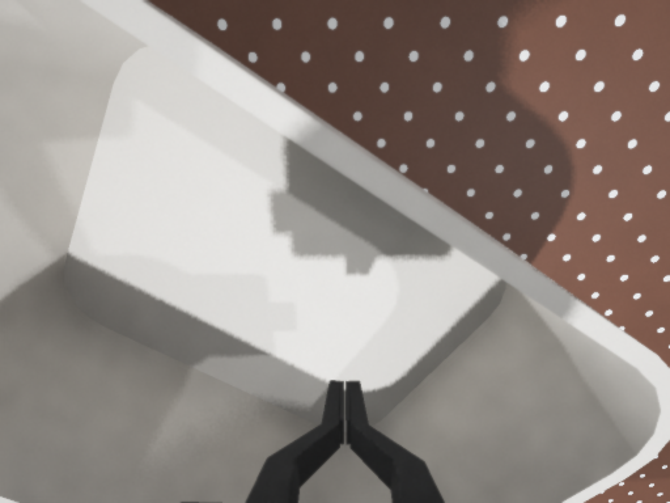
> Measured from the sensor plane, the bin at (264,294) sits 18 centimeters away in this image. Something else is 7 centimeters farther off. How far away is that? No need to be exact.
25 centimeters
